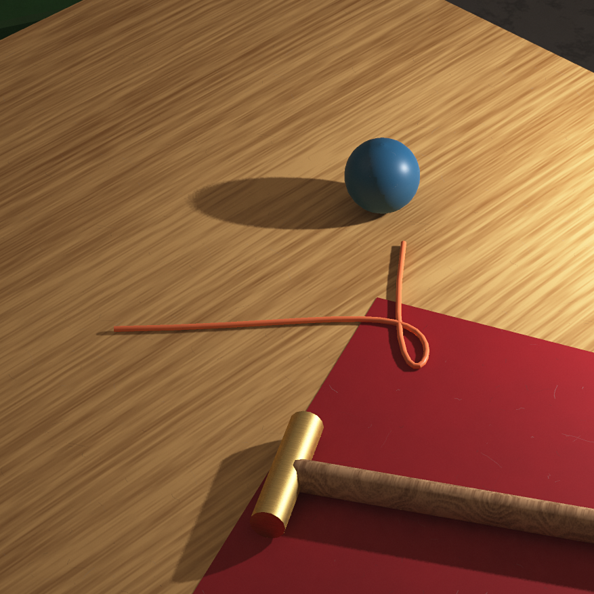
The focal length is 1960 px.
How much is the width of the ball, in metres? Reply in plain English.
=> 0.06 metres wide.
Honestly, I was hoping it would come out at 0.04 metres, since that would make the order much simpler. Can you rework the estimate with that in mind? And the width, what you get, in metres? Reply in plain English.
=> Maybe 0.06 metres.
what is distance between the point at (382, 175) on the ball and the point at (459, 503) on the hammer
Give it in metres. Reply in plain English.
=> That's roughly 0.37 metres.
